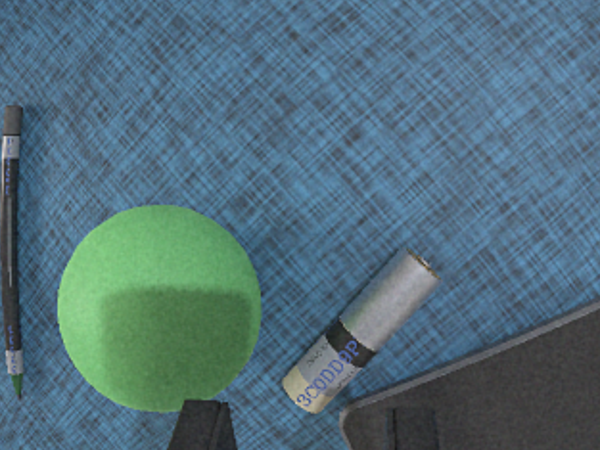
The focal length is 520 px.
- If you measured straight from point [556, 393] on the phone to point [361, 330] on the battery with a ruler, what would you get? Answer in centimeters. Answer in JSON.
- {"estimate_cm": 7.7}
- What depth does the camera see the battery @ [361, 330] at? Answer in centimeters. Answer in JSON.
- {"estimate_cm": 16.8}
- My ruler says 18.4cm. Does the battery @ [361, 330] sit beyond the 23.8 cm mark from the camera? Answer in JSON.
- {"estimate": false}
